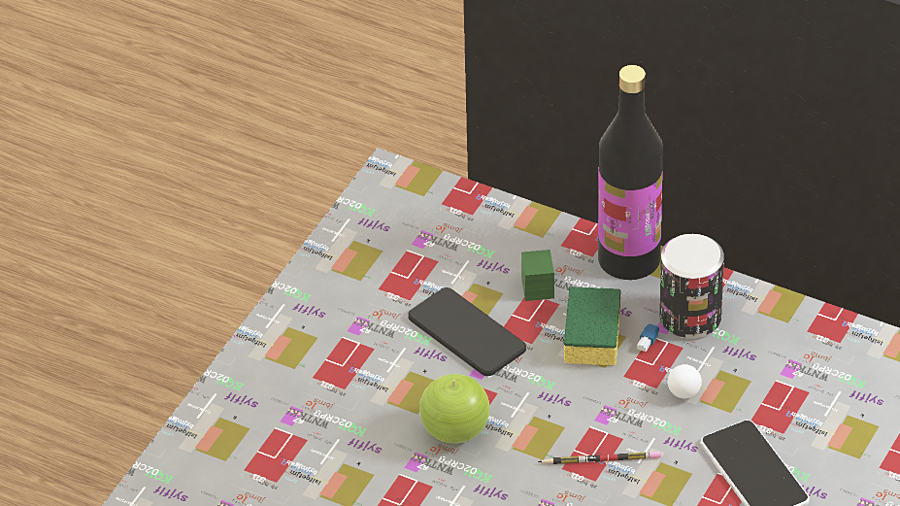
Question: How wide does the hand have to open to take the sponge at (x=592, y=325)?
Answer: 0.06 m.

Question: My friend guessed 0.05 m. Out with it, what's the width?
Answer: 0.06 m.

